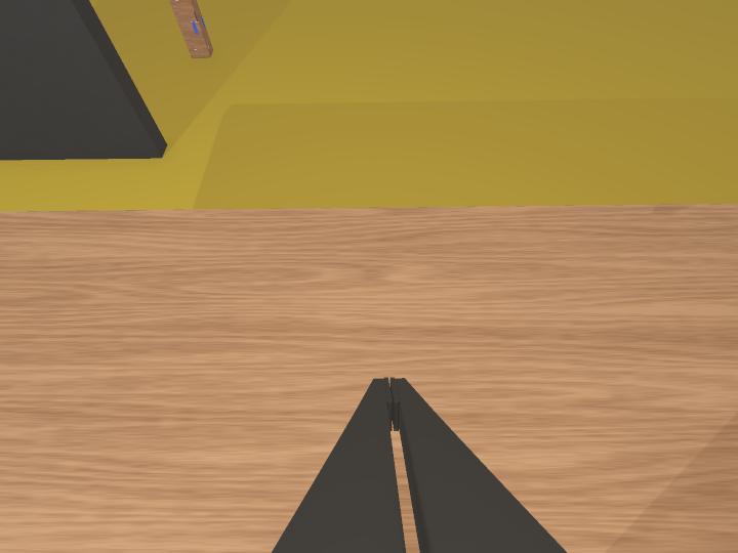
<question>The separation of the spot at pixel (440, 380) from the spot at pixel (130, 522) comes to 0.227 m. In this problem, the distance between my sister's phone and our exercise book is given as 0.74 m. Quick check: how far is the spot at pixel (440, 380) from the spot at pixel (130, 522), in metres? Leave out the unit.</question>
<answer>0.227</answer>
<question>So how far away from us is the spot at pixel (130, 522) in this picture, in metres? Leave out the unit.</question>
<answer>0.253</answer>
